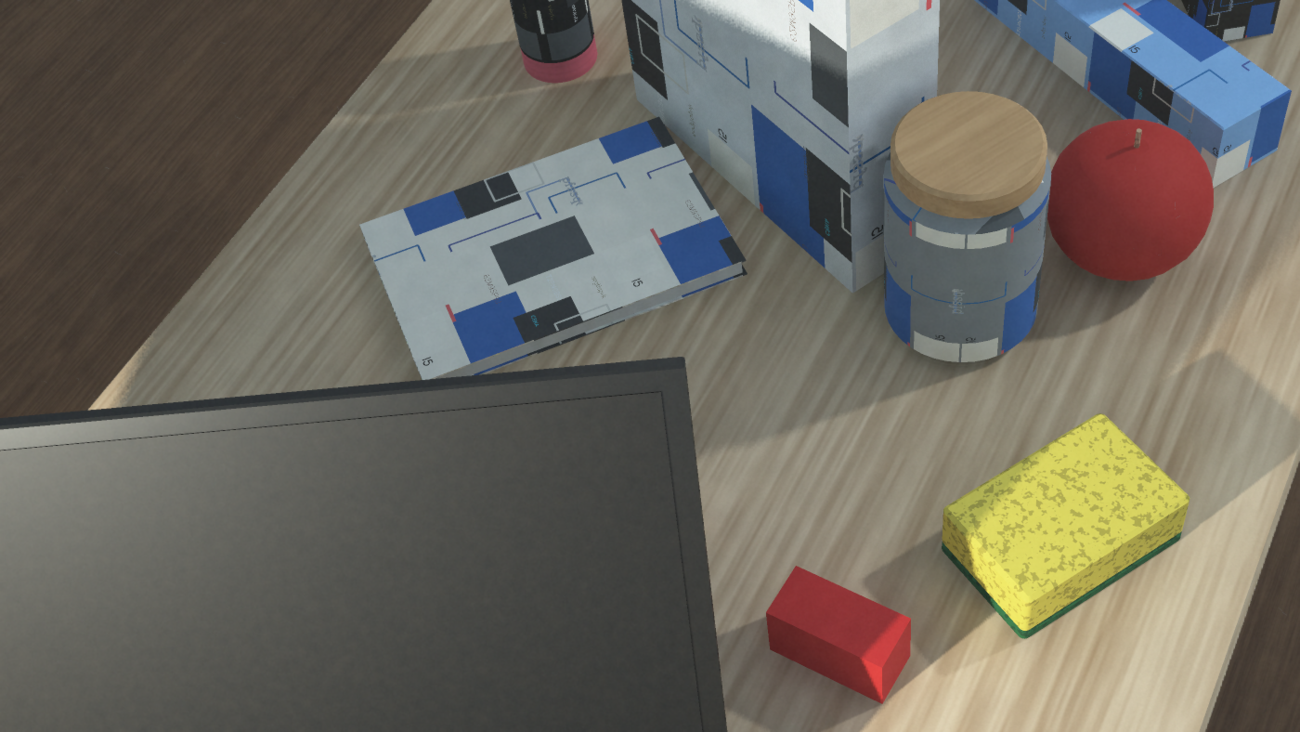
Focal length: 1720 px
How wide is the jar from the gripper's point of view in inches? 2.8 inches
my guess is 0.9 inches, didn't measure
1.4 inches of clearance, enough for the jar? Nope
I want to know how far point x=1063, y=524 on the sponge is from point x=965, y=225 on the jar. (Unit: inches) 5.3 inches
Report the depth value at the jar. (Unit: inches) 29.5 inches
